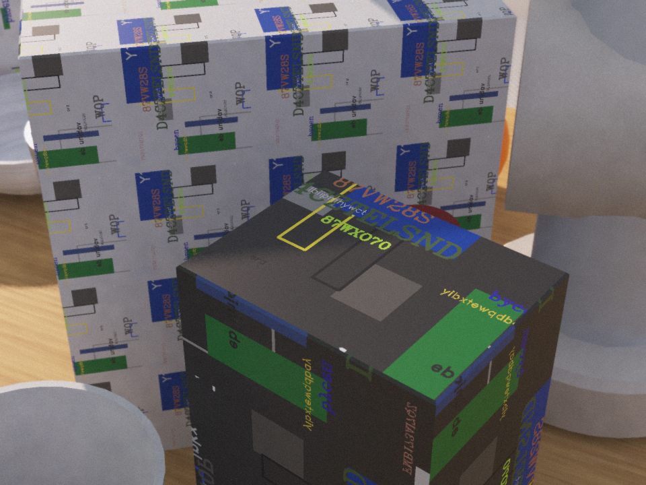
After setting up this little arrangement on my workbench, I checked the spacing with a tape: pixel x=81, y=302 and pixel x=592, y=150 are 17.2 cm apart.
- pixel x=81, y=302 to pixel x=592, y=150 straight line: 17.2 cm
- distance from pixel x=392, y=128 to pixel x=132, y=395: 13.2 cm
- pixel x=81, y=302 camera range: 34.1 cm
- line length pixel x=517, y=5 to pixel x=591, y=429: 201.4 cm
